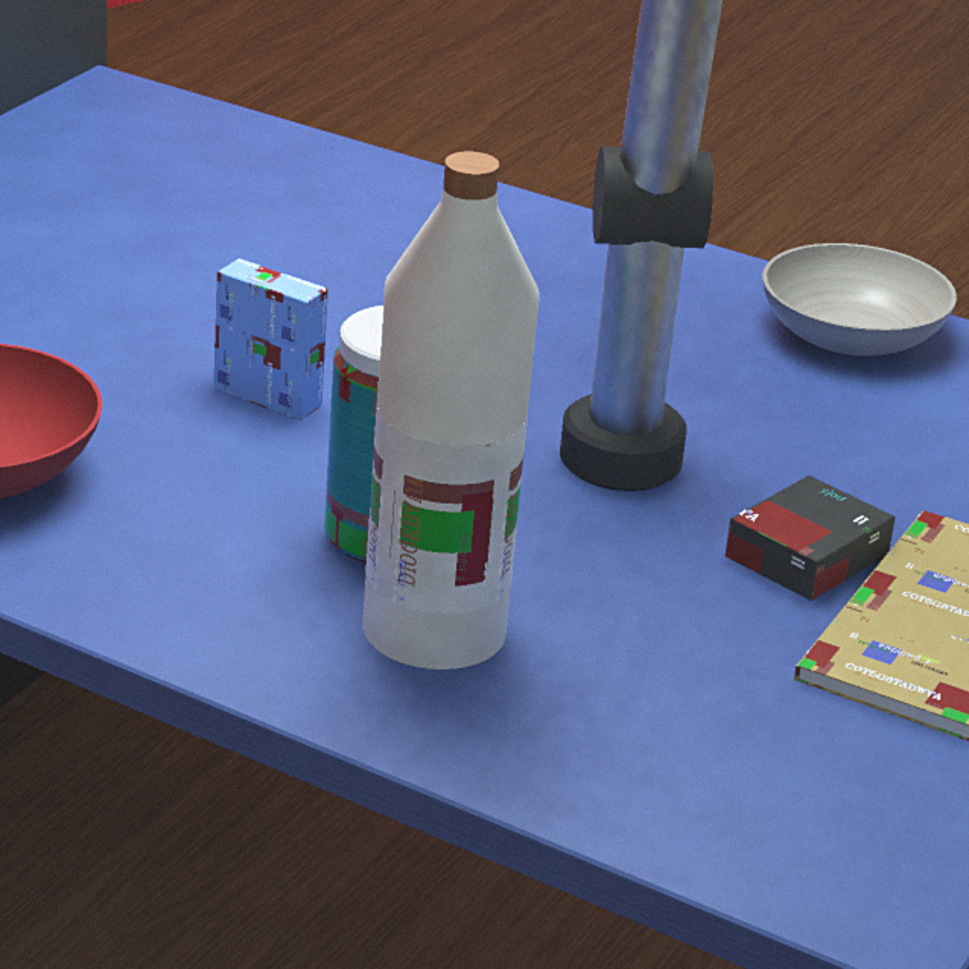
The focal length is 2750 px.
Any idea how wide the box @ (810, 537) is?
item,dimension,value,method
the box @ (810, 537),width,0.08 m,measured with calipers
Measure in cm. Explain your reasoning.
Physical size = 8.0 cm (as stated)
Answer: 8.0 cm
